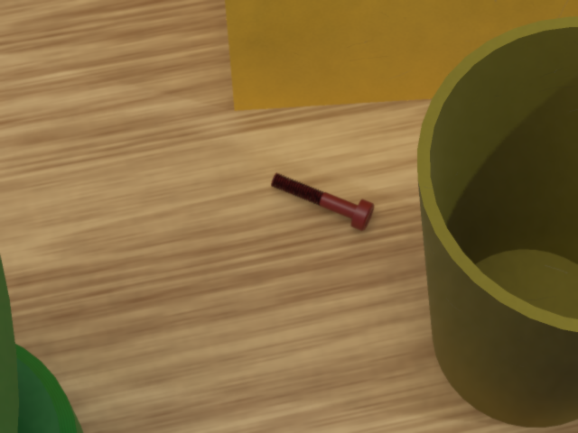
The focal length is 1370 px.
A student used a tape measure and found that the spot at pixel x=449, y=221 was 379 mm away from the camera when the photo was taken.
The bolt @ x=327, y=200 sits 428 mm from the camera.
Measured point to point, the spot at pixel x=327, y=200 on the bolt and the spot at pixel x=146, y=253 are 59 mm apart.
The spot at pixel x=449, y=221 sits 379 mm from the camera.
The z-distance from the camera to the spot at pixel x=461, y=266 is 308 mm.
